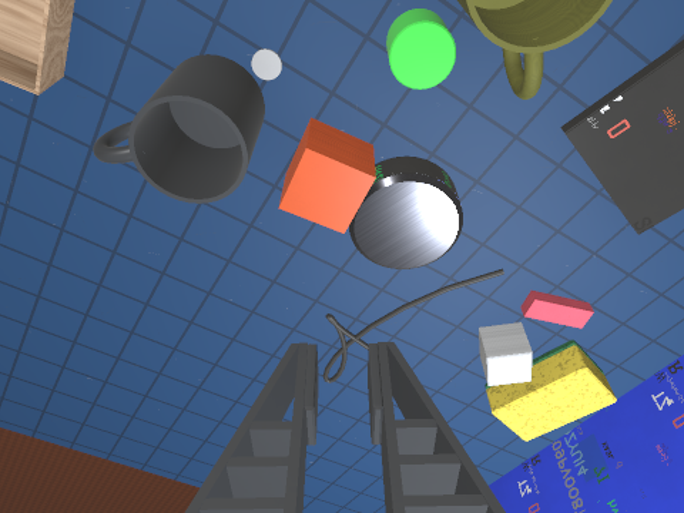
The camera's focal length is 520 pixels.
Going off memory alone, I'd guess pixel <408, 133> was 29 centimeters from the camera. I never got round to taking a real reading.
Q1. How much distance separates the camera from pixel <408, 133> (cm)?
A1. Around 37.6 centimeters

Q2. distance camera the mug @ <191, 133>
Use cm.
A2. Around 37.5 centimeters

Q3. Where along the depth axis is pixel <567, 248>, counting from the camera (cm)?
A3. Around 43.6 centimeters

